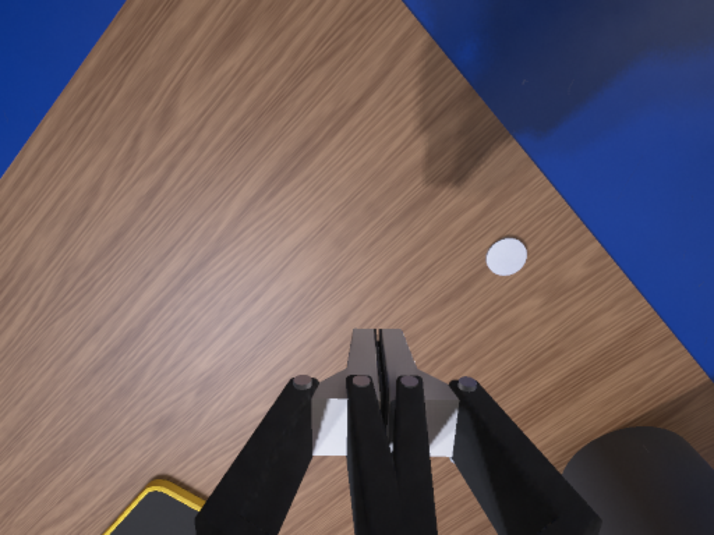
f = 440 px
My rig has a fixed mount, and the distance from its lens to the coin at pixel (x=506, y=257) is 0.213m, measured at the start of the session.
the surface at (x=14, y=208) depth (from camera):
0.207m
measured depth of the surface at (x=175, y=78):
0.185m
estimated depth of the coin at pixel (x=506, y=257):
0.213m
